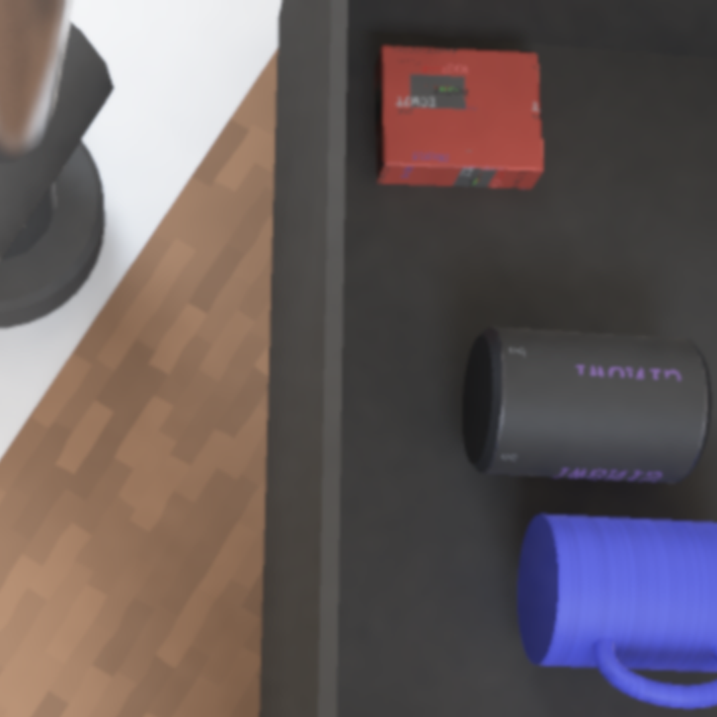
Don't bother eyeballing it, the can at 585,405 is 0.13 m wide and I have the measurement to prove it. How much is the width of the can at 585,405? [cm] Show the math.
Real size ≈ 13.0 cm (as stated)
So the width is 13.0 cm.
